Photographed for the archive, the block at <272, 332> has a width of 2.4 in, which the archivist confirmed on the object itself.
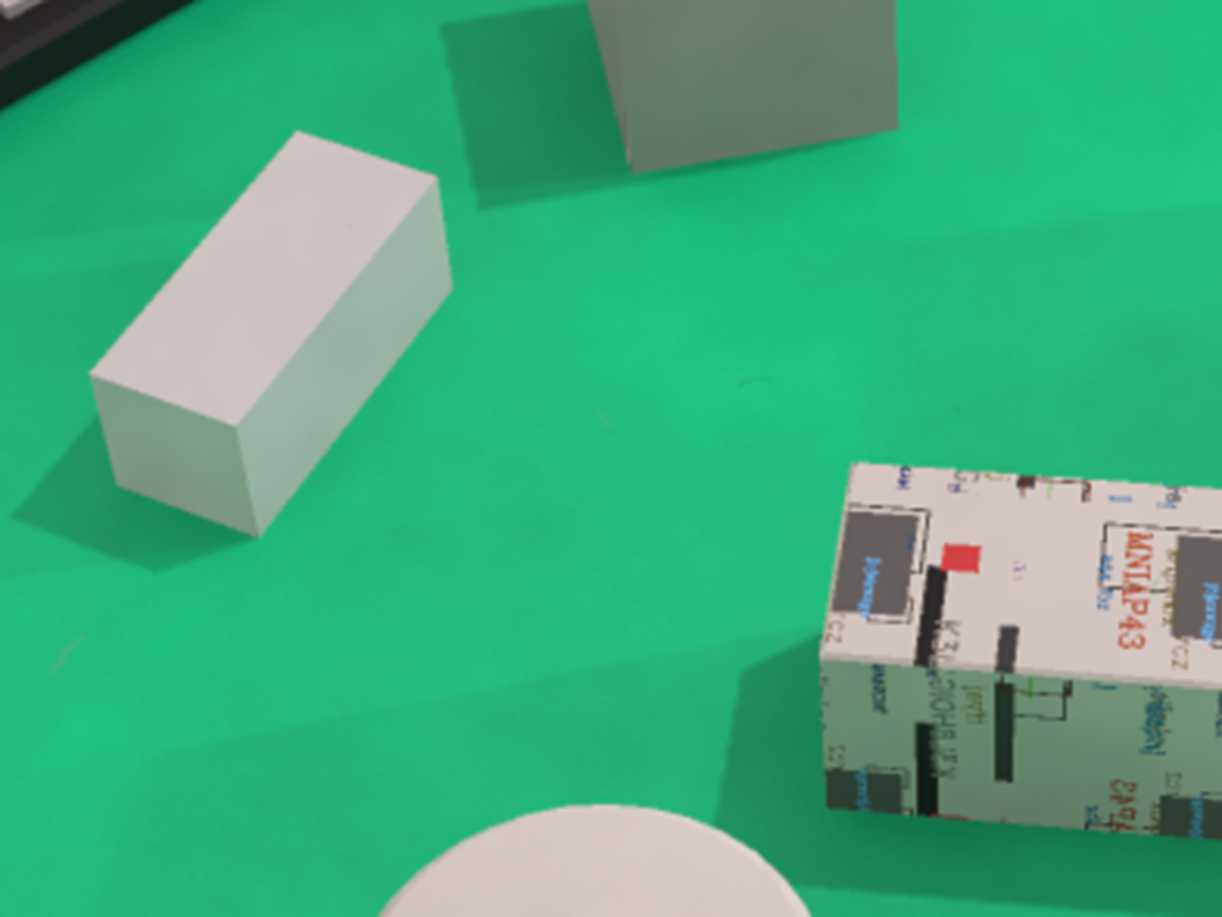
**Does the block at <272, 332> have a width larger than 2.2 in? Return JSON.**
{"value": true}

